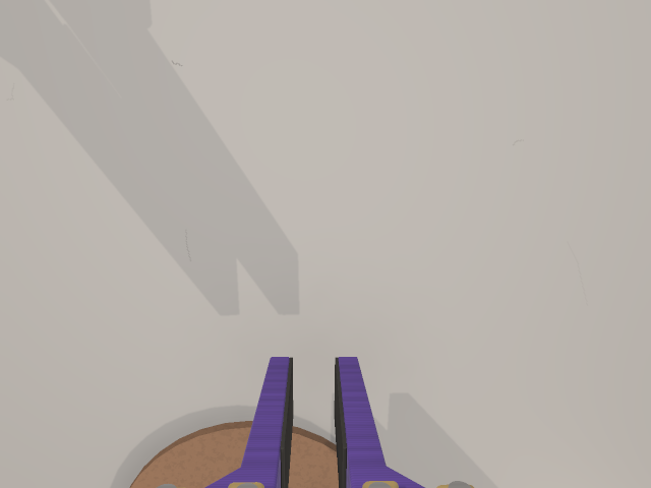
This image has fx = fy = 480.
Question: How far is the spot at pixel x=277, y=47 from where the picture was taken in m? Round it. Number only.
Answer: 0.14

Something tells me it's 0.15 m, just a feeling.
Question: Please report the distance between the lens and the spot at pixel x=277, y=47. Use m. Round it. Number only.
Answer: 0.14

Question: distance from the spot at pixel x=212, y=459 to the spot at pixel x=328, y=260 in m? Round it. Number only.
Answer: 0.08

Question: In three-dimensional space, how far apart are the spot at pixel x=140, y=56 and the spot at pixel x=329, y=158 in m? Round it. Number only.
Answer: 0.06

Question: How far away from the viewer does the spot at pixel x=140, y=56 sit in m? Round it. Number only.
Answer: 0.14

